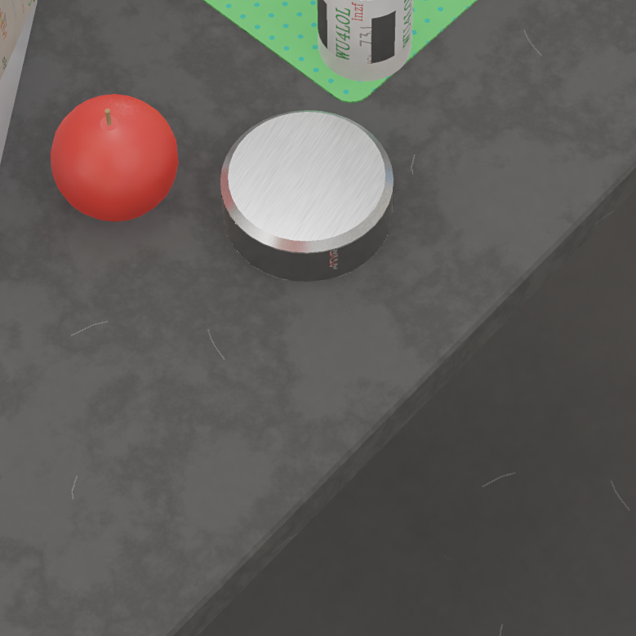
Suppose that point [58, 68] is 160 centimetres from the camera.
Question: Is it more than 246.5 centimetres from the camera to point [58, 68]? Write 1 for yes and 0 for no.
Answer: 0

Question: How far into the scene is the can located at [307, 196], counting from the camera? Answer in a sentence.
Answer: The distance between the lens and the can located at [307, 196] is 148.3 centimetres.

